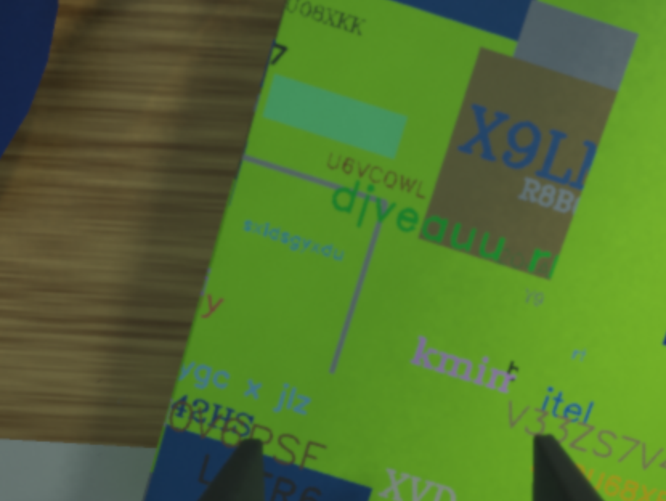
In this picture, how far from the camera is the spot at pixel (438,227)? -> 0.129 m.
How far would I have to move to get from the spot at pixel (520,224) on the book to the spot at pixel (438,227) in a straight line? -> 0.02 m.
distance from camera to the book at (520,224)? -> 0.126 m.
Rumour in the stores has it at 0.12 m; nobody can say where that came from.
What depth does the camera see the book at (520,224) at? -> 0.126 m.
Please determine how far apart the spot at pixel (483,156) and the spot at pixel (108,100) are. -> 0.115 m.
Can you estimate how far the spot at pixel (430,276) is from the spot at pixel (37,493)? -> 0.153 m.
